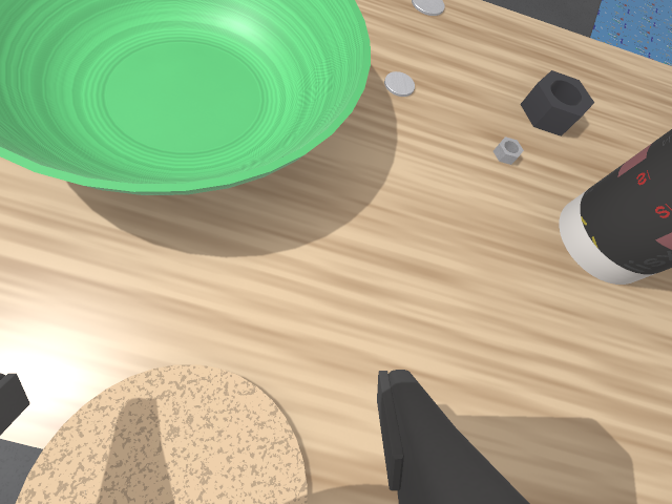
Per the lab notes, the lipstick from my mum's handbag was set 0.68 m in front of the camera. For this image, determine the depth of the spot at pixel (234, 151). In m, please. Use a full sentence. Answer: Seen from the camera, the spot at pixel (234, 151) lies at a depth of 0.179 m.
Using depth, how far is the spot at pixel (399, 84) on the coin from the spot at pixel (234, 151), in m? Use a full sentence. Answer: The vector from the spot at pixel (399, 84) on the coin to the spot at pixel (234, 151) has a length of 0.109 m.
